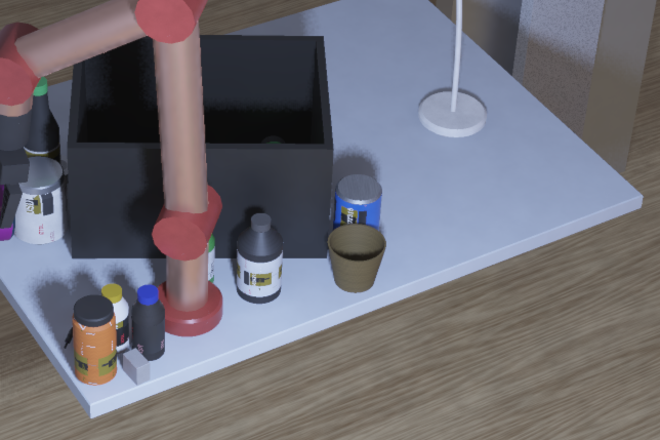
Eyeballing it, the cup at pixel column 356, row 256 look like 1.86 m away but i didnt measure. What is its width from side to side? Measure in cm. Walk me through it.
Depth ~ 302.1 cm
Edge pixels: (330, 258), (381, 258)
Size in pixels = 381 - 330 = 51 px
Focal length ~ 1970 px
True size = depth * size in pixels / focal length = 302.1 * 51 / 1970 = 7.8 cm
